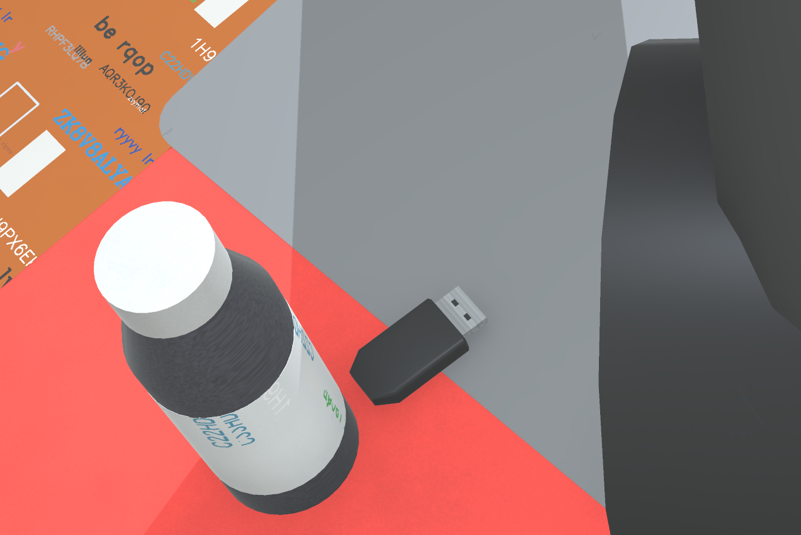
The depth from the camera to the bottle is 42.8 cm.
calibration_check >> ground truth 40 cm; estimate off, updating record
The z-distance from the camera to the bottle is 40 cm.
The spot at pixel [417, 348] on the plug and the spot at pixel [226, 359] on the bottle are 8.5 cm apart.
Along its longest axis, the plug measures 3.8 cm.
